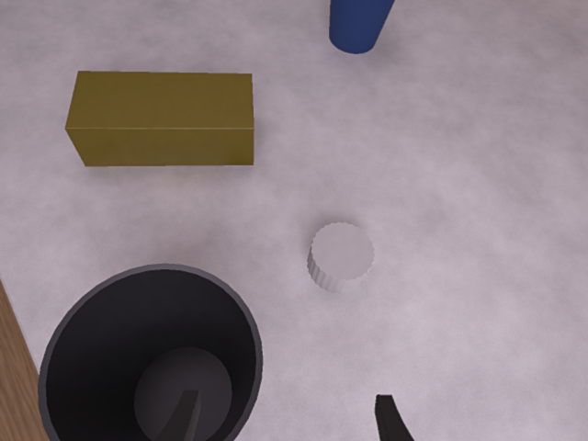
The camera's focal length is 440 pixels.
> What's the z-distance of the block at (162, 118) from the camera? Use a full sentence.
In camera coordinates, the block at (162, 118) has a depth of 12.6 in.
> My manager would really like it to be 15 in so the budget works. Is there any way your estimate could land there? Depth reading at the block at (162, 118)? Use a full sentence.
The block at (162, 118) has a depth from the camera of 12.6 in.
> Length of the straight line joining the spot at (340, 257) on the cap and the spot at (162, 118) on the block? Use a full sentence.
As the crow flies, the spot at (340, 257) on the cap to the spot at (162, 118) on the block is 6.4 in.
